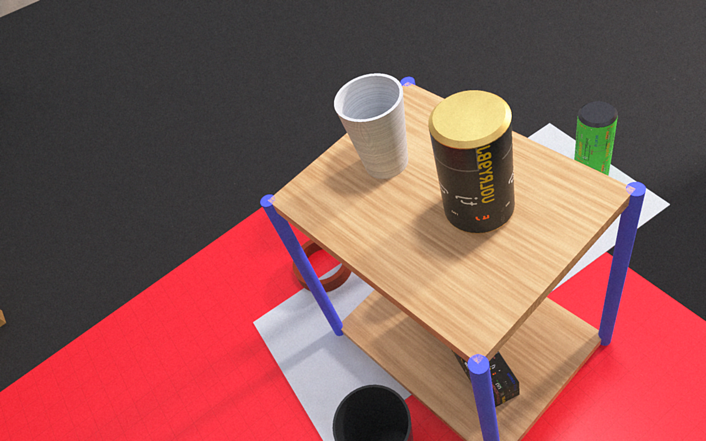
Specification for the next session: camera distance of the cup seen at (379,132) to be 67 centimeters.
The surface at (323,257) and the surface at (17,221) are 171 centimeters apart.
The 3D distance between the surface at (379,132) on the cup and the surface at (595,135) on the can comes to 43 centimeters.
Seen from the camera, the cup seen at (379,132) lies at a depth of 55 centimeters.
